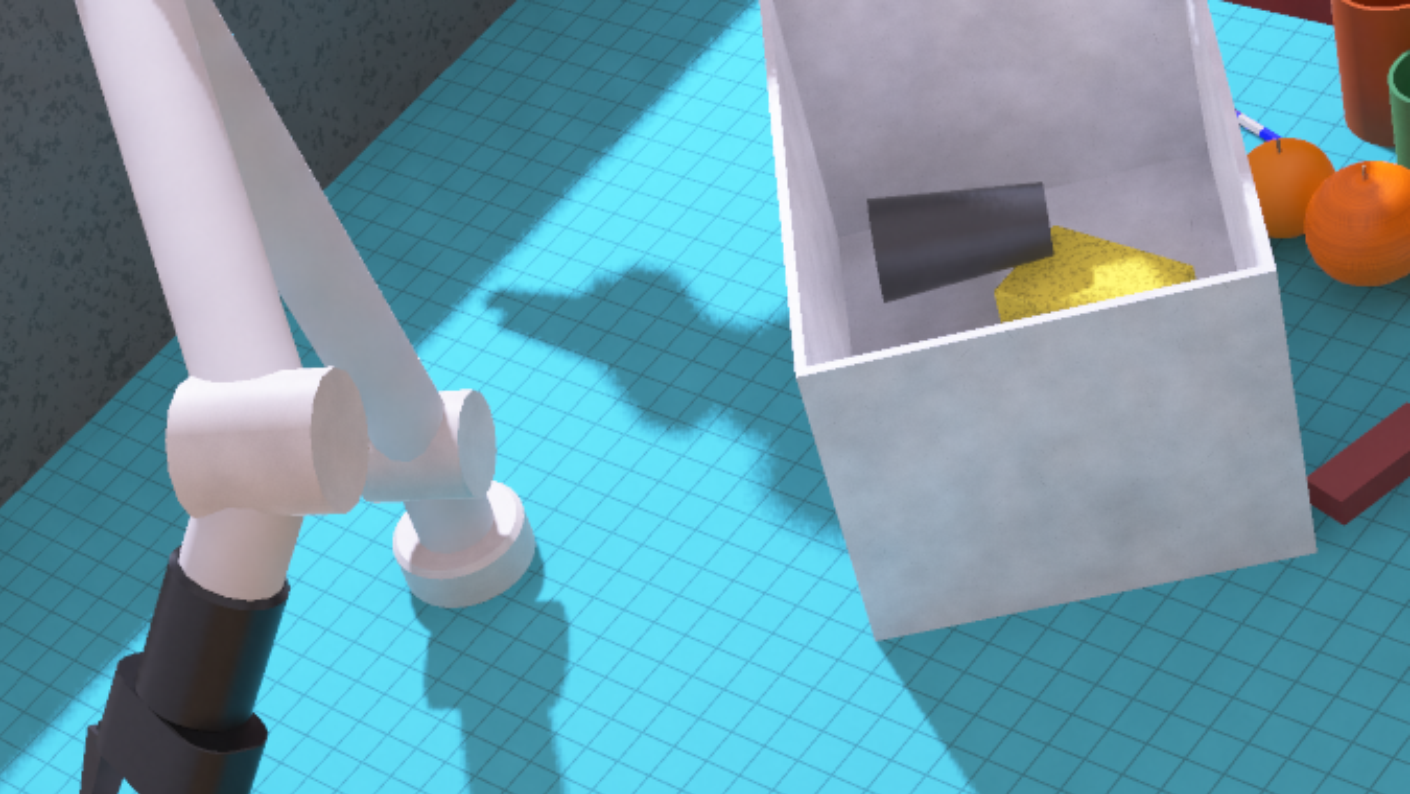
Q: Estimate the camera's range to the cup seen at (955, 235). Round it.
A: 197 centimeters
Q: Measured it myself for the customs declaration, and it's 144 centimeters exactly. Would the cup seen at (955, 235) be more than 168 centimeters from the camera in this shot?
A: nope
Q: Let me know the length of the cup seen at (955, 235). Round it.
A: 8 centimeters
